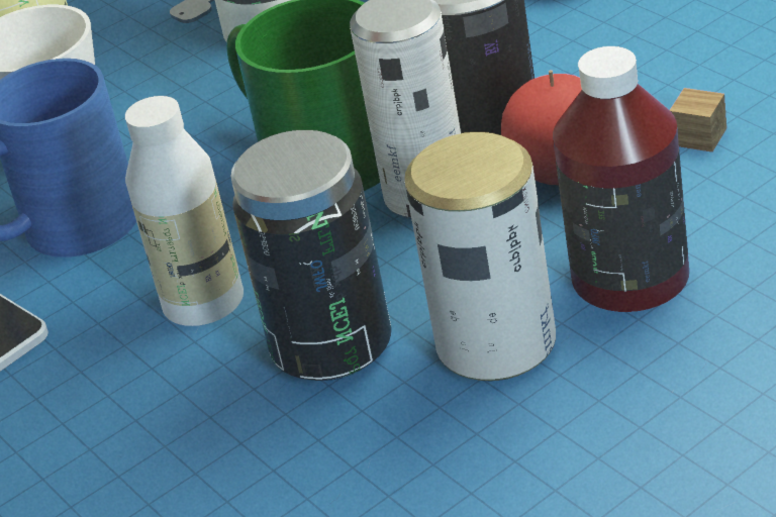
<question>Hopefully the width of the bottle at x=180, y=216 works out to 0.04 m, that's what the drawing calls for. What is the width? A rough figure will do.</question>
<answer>About 0.05 m</answer>
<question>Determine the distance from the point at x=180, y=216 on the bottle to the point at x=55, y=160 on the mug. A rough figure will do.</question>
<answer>About 0.12 m</answer>
